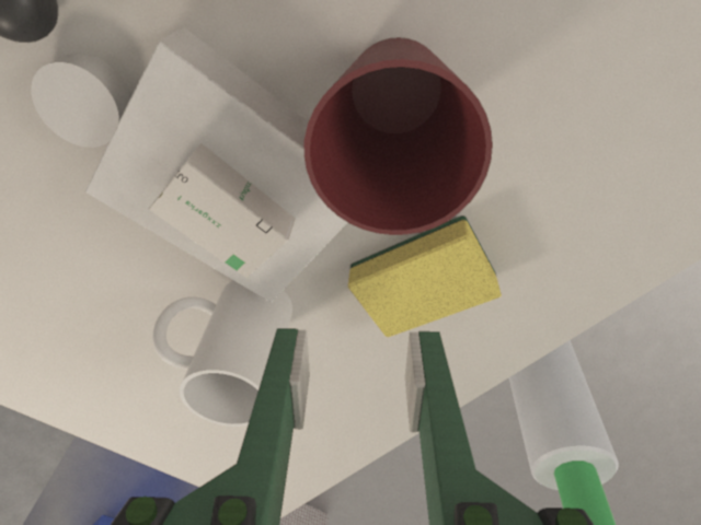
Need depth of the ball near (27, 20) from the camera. Roughly 26.8 centimetres
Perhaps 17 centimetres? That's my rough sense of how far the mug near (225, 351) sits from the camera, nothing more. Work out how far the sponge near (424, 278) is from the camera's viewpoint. Roughly 36.5 centimetres
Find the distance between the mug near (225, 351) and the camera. Roughly 34.8 centimetres
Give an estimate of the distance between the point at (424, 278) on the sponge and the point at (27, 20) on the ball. Roughly 29.5 centimetres
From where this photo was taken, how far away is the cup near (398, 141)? Roughly 31.7 centimetres
